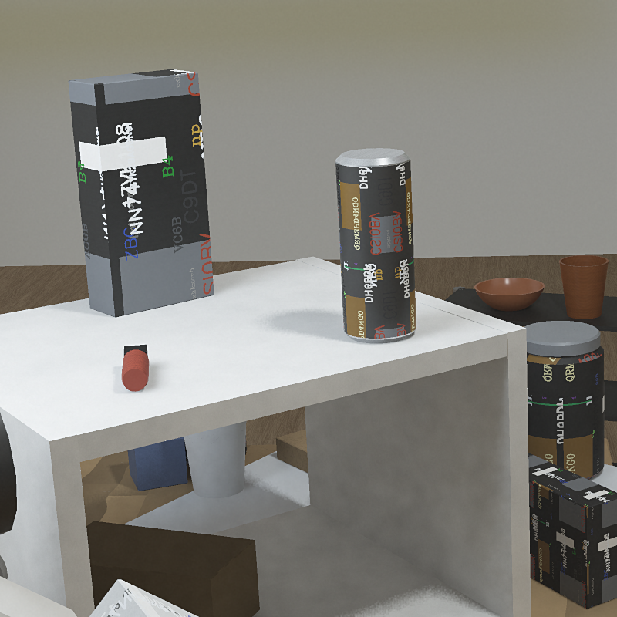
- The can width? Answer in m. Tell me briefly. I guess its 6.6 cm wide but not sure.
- The width across the can works out to 0.052 m.
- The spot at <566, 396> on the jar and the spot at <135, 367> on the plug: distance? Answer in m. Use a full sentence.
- The segment joining the spot at <566, 396> on the jar and the spot at <135, 367> on the plug has a length of 0.558 m.
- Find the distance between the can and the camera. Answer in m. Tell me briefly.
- Measured from the camera, the can is 1.069 m away.
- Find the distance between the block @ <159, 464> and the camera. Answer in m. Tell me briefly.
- Measured from the camera, the block @ <159, 464> is 1.496 m away.
